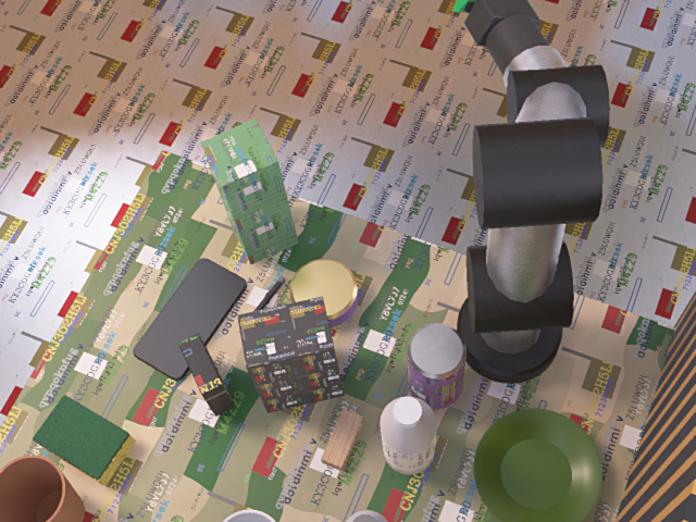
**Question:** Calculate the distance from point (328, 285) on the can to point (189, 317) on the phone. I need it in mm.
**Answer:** roughly 184 mm

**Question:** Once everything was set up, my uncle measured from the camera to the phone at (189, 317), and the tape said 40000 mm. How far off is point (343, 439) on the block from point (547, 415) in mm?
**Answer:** roughly 243 mm

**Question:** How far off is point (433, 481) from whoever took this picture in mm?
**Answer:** roughly 1162 mm

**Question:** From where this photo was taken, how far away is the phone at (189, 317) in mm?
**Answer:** 40000 mm can't be right. It looks like about 1266 mm.

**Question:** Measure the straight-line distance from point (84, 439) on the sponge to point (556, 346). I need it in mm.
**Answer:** roughly 573 mm

